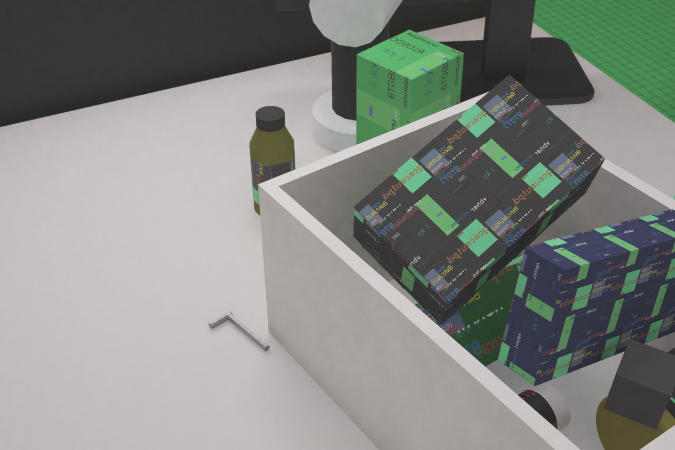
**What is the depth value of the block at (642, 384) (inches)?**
26.3

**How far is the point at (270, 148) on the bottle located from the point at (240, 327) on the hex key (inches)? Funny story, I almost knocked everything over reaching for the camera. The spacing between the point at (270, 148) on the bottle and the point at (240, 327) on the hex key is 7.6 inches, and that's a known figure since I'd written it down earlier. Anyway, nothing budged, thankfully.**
7.6

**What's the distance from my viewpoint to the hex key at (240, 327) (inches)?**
34.8

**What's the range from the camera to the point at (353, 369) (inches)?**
30

